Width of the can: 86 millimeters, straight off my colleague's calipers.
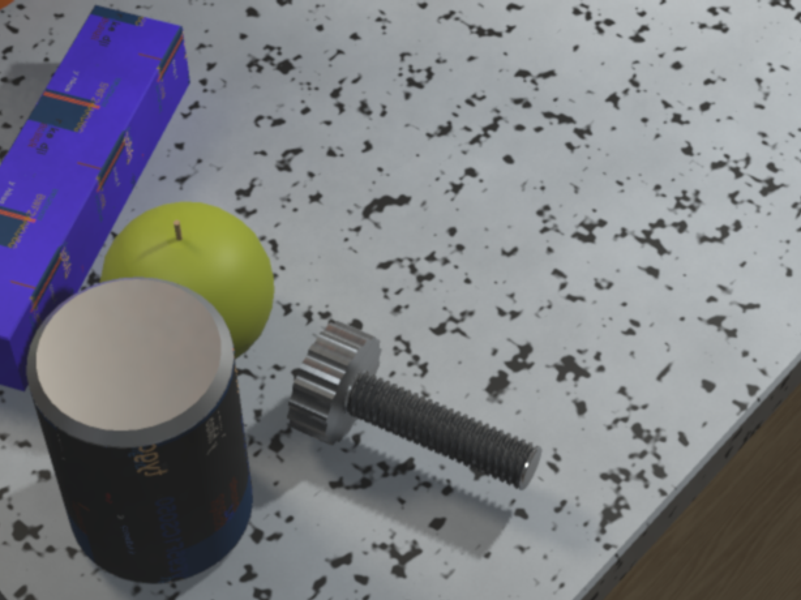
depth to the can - 803 millimeters.
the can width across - 86 millimeters.
